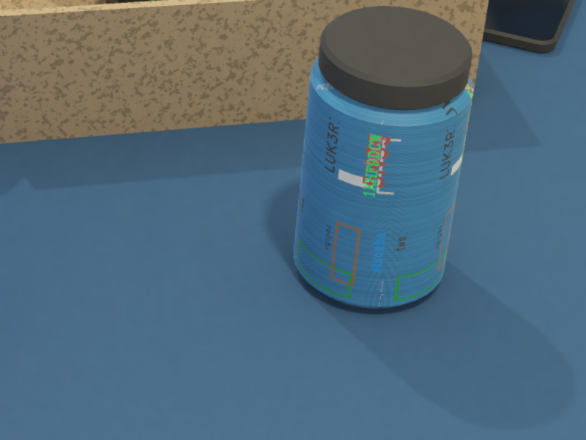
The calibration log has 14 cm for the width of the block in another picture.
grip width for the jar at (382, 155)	7.1 cm
